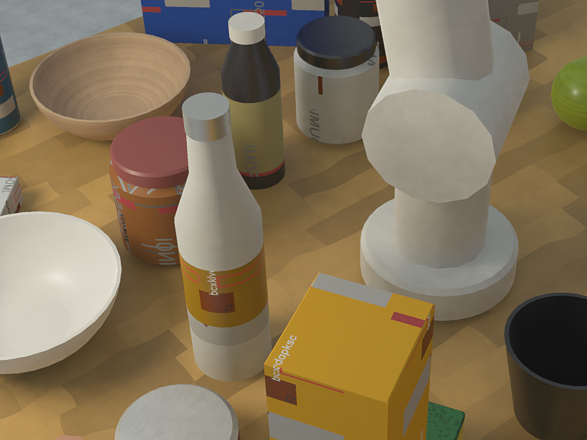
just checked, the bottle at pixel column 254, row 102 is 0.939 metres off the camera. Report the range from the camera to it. The camera is 0.939 metres from the bottle at pixel column 254, row 102.
